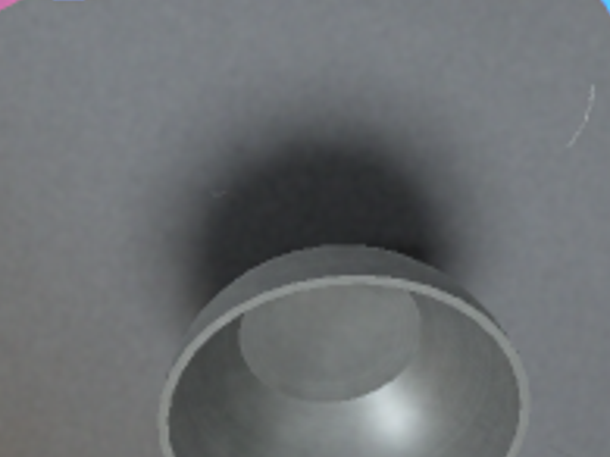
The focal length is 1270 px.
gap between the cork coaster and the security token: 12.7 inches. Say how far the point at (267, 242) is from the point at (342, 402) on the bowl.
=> about 2.8 inches
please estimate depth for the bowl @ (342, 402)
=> about 17.7 inches
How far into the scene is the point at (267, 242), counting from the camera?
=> about 16.3 inches
